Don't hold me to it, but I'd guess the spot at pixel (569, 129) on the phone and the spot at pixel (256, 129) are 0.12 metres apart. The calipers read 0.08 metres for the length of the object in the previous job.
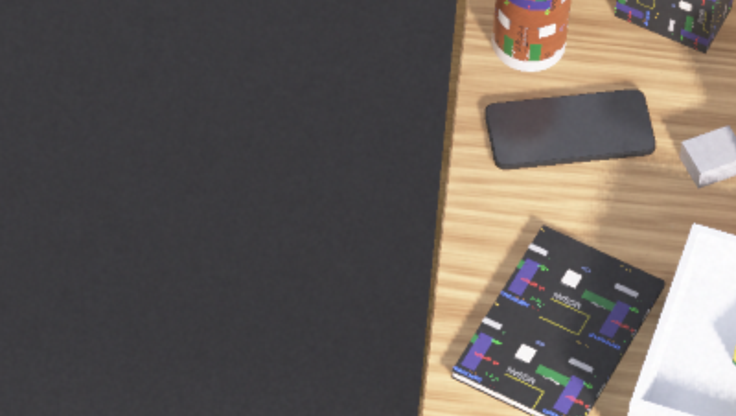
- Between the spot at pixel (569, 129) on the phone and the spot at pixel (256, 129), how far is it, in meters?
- approx. 1.18 metres
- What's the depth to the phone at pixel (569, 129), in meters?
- approx. 3.83 metres
